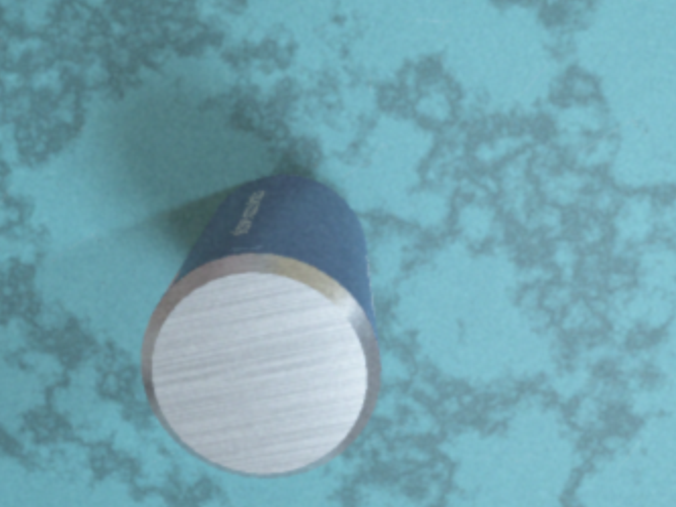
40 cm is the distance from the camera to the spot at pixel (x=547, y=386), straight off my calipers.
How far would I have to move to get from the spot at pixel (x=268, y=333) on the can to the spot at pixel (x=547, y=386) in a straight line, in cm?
19 cm.
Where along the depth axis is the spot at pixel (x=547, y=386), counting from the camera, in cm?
40 cm.
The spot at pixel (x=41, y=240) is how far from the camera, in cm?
38 cm.
